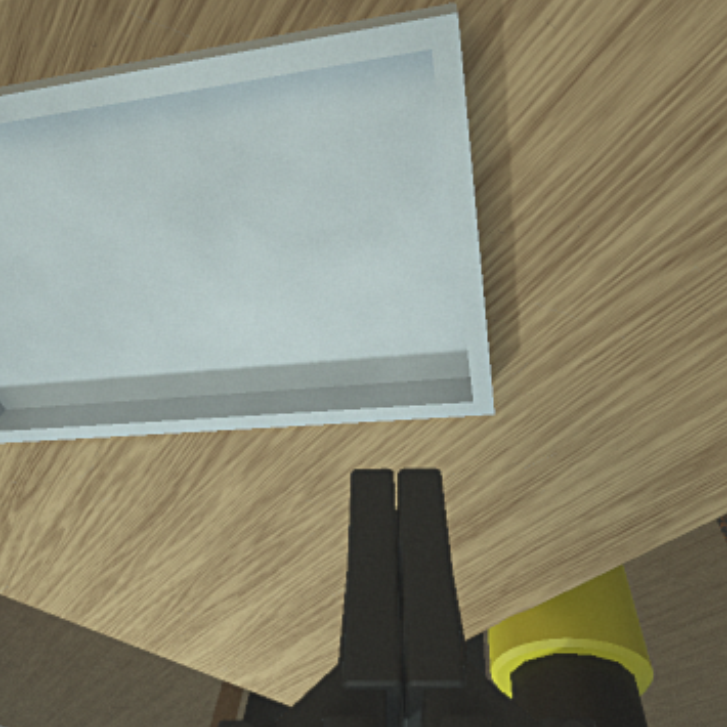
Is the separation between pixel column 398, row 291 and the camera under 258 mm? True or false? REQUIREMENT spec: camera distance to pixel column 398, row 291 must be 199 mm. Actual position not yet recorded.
True.
